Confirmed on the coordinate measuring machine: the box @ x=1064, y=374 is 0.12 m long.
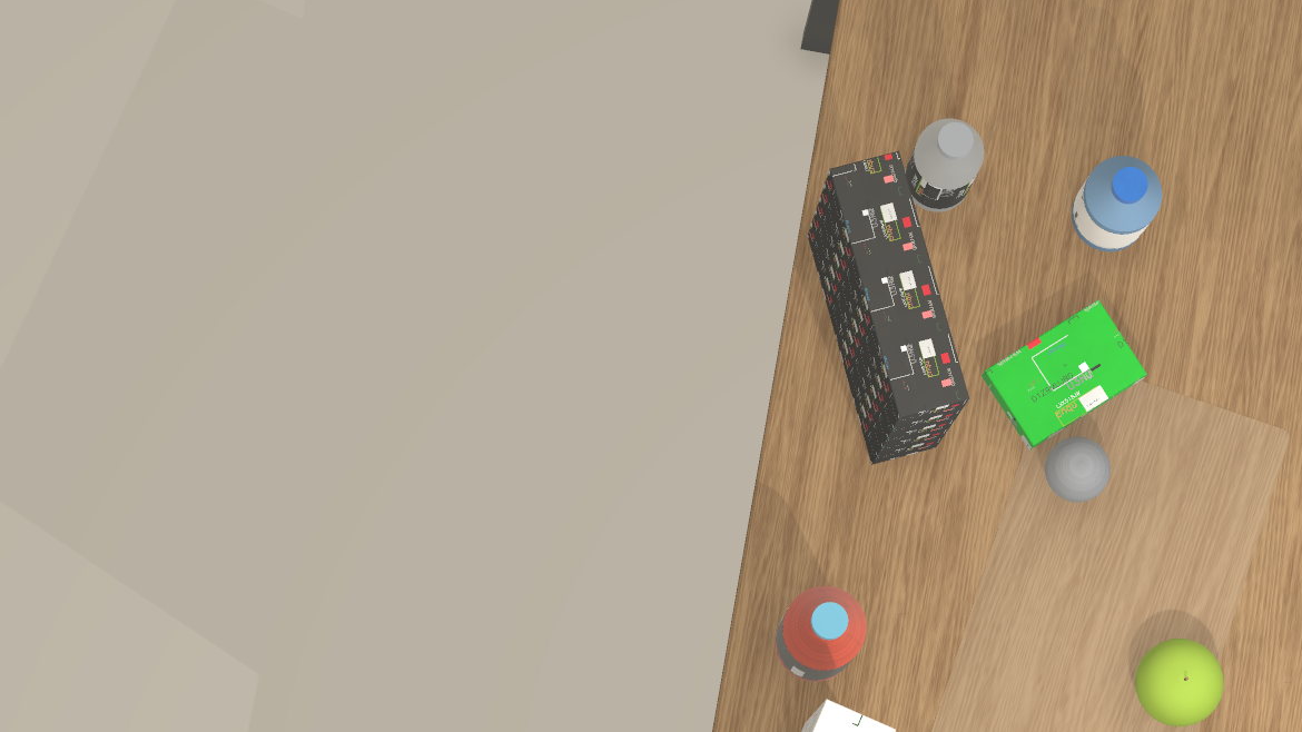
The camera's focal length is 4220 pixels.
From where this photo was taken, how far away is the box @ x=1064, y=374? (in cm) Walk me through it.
True size = 12.0 cm, as given
Opposite edges: (1005, 411), (1122, 337)
Size in pixels = sqrt((1122 - 1005)^2 + (411 - 337)^2) = 138 px
Distance from the camera = focal length * true size / size in pixels = 4220 * 12.0 / 138 = 367.0 cm
